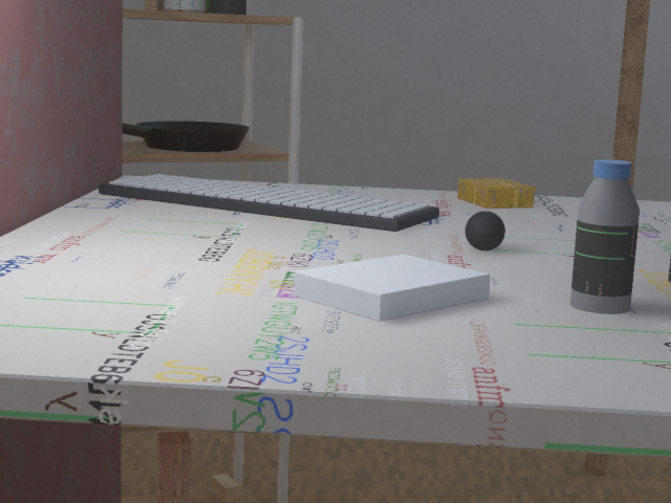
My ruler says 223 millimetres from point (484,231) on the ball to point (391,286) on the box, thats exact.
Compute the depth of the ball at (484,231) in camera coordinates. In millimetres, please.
886 millimetres.

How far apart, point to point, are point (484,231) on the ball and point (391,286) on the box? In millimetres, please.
It comes to 223 millimetres.

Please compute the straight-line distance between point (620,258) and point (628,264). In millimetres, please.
Straight line: 9 millimetres.

